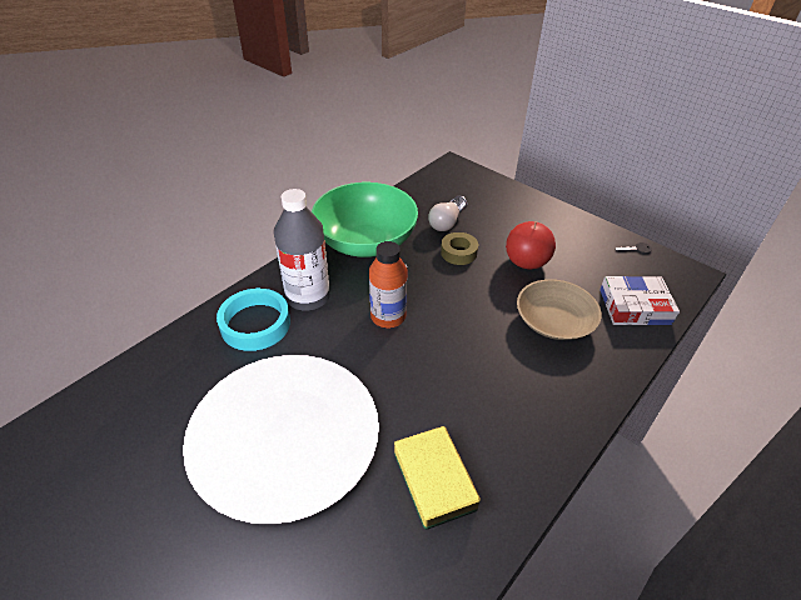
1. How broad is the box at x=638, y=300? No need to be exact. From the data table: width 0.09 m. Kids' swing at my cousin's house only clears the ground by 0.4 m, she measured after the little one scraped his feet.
0.09 m
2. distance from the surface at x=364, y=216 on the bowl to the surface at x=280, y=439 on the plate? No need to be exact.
about 0.42 m
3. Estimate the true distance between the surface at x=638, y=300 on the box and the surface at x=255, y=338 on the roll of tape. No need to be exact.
about 0.52 m
